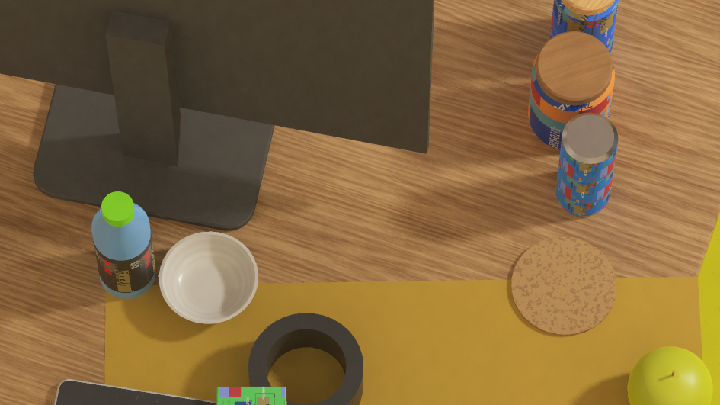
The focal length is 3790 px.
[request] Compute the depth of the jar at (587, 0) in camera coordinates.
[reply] Approx. 11.9 ft
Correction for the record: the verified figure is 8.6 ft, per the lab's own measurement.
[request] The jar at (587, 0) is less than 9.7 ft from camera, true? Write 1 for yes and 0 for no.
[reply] 1
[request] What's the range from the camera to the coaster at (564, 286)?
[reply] Approx. 8.7 ft
